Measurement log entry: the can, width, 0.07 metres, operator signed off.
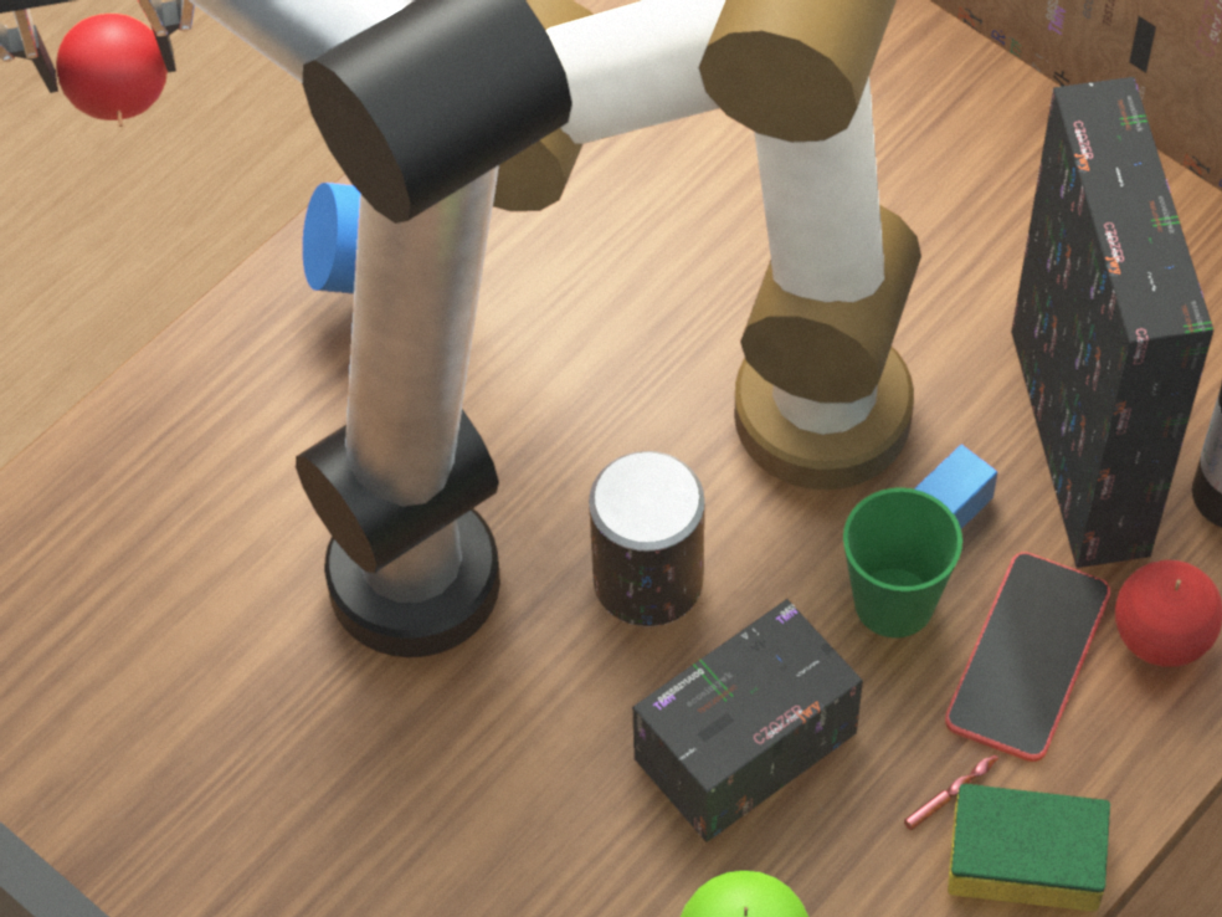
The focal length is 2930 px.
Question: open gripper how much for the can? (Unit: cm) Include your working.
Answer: Real size = 7.0 cm (as stated)
Answer: 7.0 cm
